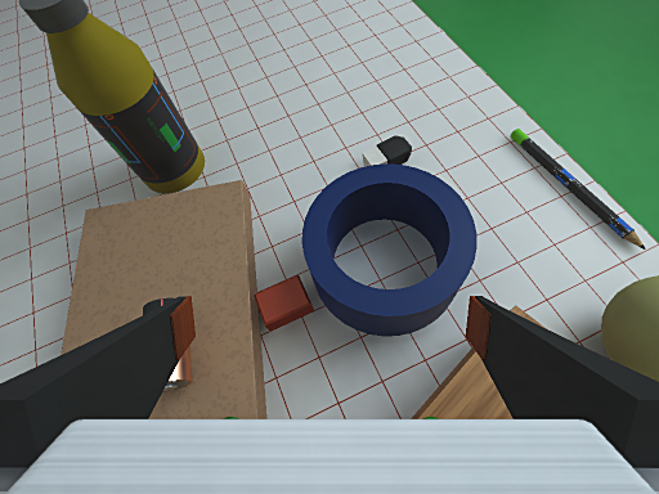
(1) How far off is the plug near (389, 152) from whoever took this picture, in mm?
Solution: 303
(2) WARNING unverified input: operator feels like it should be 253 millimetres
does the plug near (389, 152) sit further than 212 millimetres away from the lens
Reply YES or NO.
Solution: YES
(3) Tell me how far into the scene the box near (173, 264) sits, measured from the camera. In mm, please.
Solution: 264
